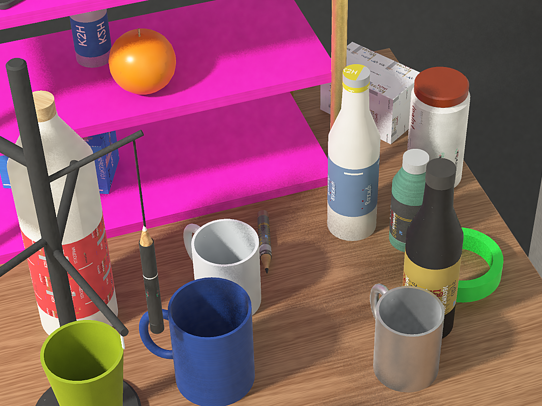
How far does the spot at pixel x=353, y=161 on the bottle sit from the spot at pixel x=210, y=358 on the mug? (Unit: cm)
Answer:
They're about 29.8 centimeters apart.
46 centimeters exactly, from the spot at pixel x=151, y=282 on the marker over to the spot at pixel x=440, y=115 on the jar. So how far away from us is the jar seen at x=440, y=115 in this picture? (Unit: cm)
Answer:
That's 145.6 centimeters.
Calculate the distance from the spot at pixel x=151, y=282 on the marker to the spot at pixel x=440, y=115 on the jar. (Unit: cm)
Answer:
I'll go with the given 46 centimeters.
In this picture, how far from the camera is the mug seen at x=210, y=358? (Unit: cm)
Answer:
125.4 centimeters.
